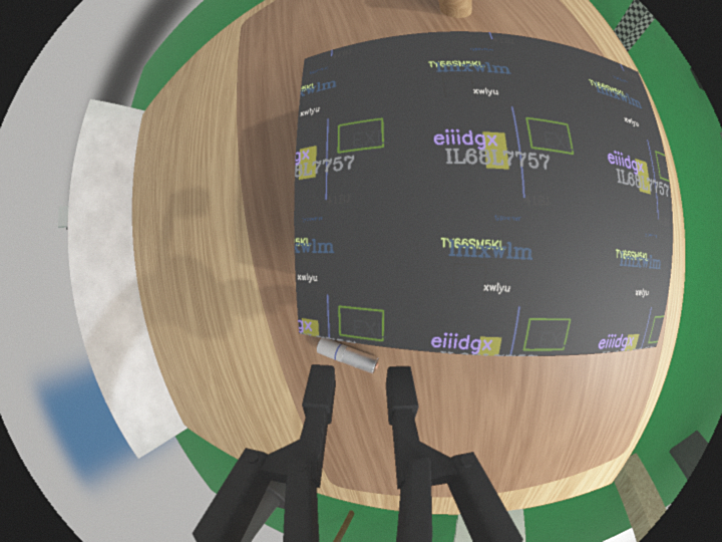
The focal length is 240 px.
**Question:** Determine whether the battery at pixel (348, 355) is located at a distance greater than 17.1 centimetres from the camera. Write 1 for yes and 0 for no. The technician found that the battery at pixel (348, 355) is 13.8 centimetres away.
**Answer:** 0

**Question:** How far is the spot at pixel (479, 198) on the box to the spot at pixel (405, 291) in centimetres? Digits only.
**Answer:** 2.9

